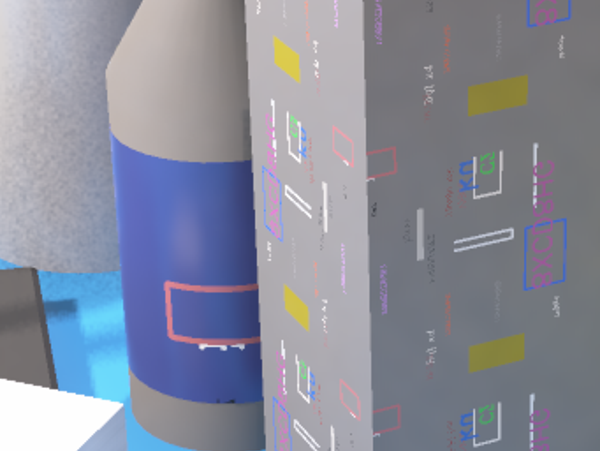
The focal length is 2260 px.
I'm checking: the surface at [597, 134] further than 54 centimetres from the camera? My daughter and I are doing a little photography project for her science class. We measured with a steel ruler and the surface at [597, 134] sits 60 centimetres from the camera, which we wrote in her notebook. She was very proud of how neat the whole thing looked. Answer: yep
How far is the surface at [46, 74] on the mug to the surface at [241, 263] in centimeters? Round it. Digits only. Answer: 16
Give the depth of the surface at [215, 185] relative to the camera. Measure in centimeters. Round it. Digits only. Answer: 71
